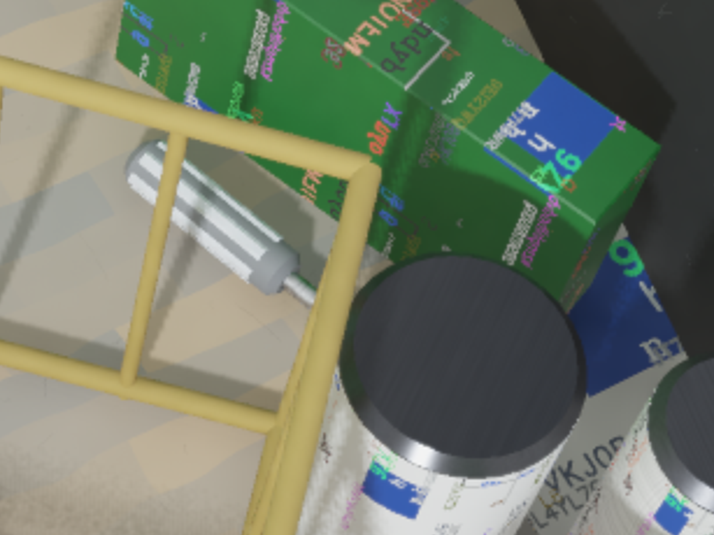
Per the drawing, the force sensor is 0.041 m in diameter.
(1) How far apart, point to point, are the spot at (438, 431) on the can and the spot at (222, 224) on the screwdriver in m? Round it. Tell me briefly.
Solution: Just about 0.16 m.
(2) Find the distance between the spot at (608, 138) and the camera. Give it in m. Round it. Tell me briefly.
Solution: 0.79 m from the camera.
